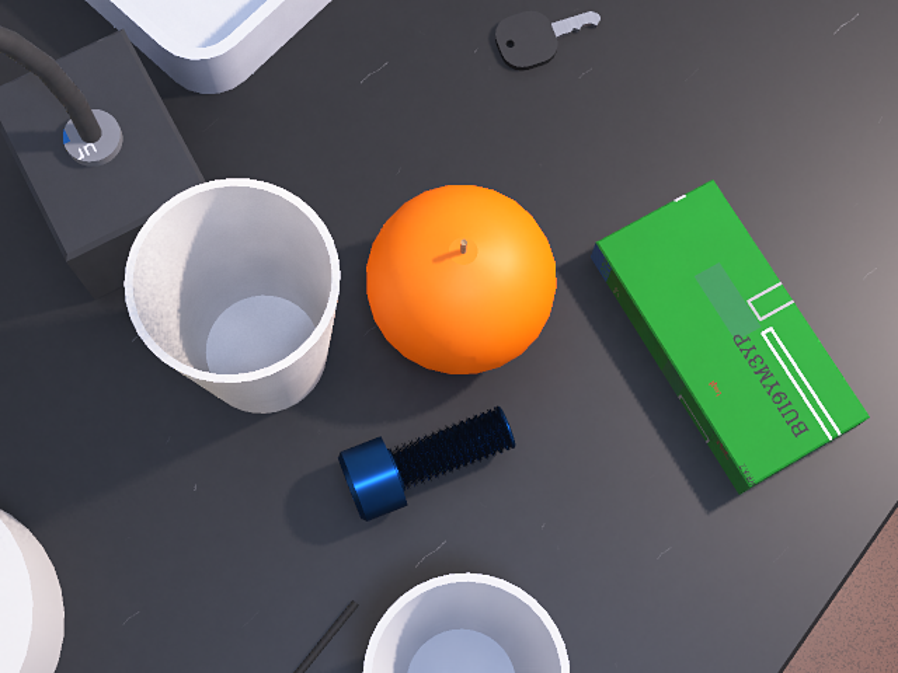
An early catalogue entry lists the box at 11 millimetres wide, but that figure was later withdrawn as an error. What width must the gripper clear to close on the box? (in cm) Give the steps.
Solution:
Depth ≈ 59.6 cm
Opposite edges: (664, 373), (789, 295)
Apparent span = √((789 − 664)² + (373 − 295)²) = 147 px
Focal length ≈ 1390 px
Real span = depth × apparent span / focal length = 59.6 × 147 / 1390 = 6.3 cm
